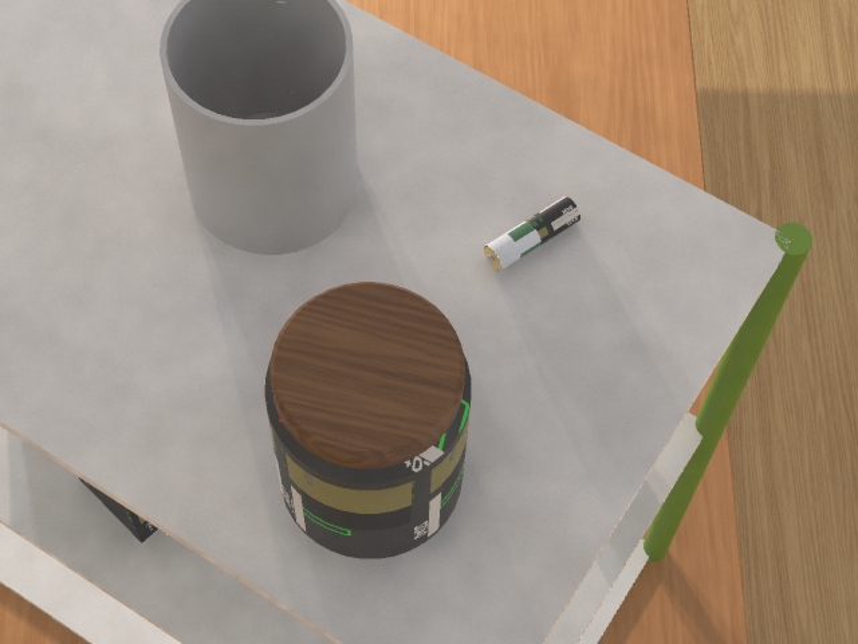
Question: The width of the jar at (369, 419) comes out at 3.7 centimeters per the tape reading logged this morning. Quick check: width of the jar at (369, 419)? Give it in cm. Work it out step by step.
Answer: True span = 3.7 cm (your figure)
So the width is 3.7 cm.
